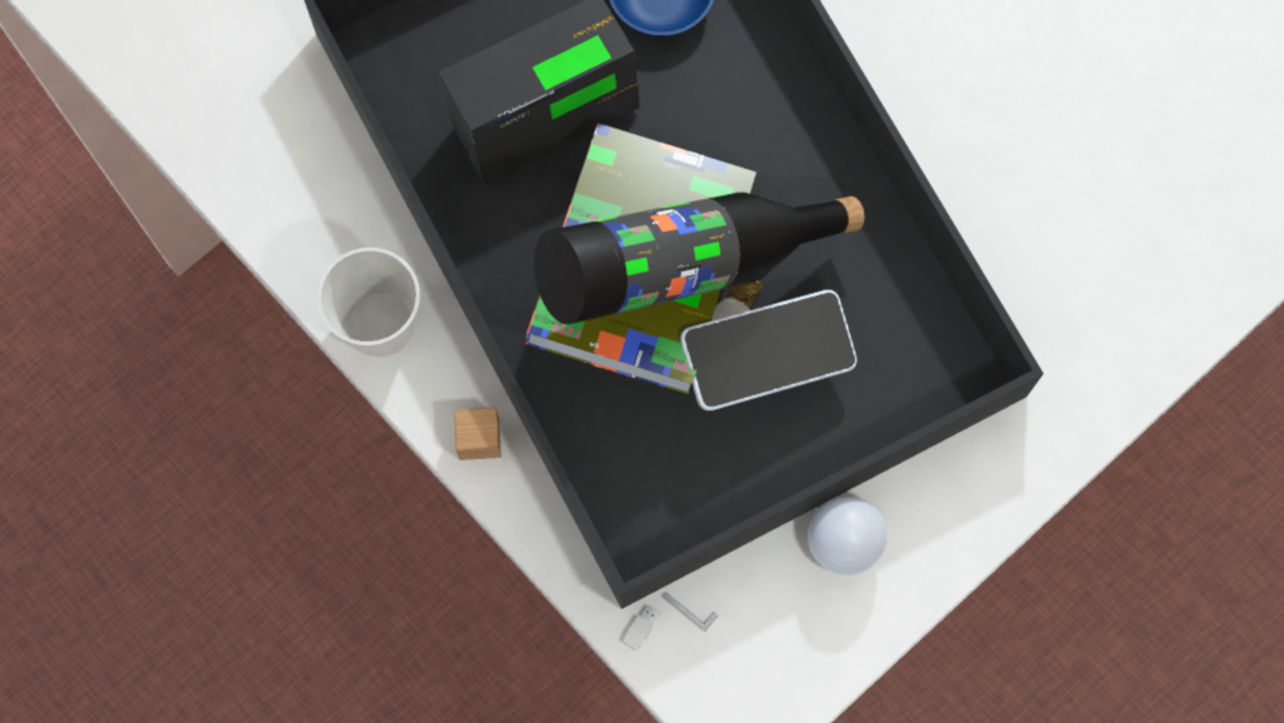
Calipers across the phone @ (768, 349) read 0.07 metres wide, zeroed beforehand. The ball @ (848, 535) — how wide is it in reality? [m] 0.06 metres
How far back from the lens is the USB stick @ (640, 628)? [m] It's 1.66 metres away.
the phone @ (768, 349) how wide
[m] The answer is 0.07 metres.
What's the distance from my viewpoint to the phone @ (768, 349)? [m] The depth is 1.66 metres.
